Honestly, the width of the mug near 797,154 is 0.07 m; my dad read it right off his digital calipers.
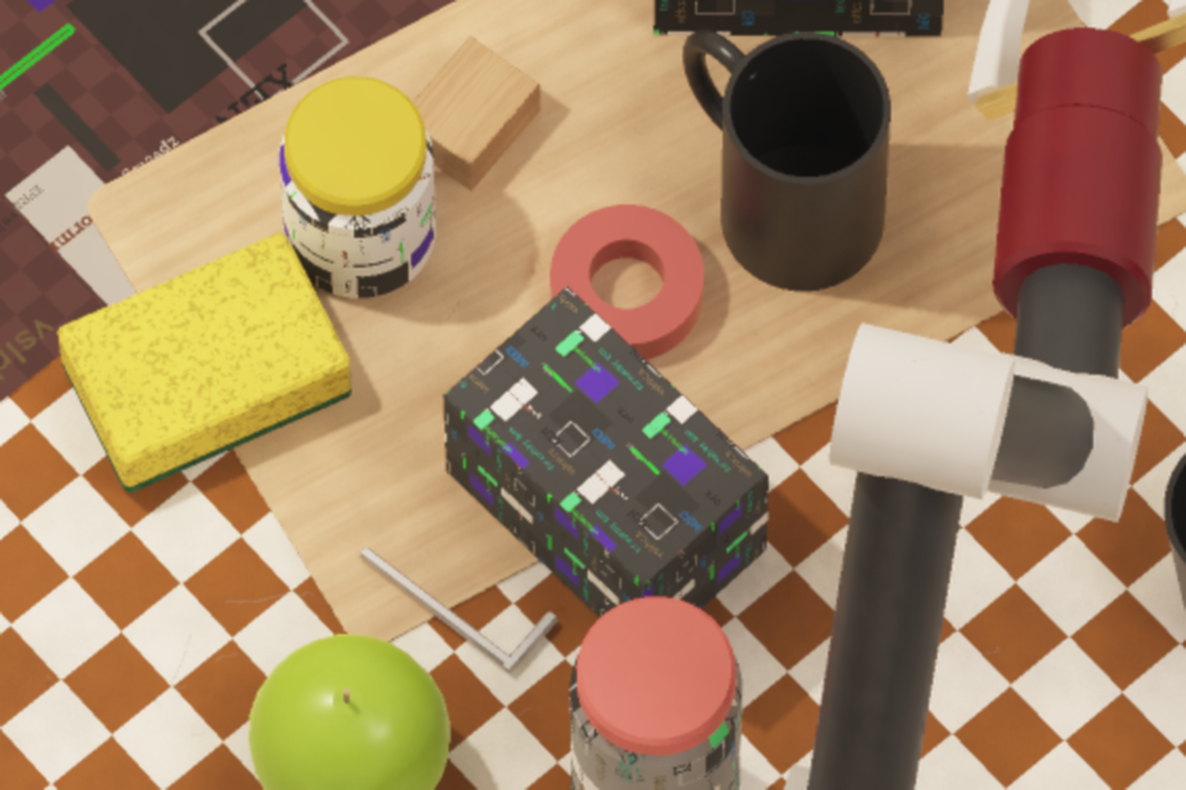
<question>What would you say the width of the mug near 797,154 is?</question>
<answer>0.07 m</answer>
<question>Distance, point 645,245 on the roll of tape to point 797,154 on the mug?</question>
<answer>It comes to 0.08 m.</answer>
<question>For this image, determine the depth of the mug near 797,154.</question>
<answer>4.26 m from the camera.</answer>
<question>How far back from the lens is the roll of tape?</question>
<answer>That's 4.22 m.</answer>
